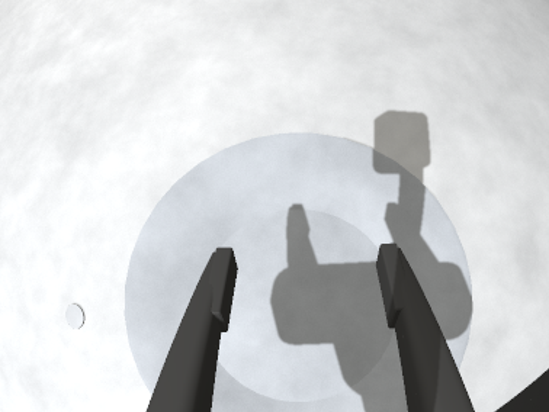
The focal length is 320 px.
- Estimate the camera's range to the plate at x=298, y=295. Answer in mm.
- The camera is 206 millimeters from the plate at x=298, y=295.
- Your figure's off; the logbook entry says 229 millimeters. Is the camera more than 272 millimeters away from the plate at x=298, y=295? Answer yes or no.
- No
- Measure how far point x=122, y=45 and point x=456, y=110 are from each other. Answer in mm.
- Straight line: 365 millimeters.
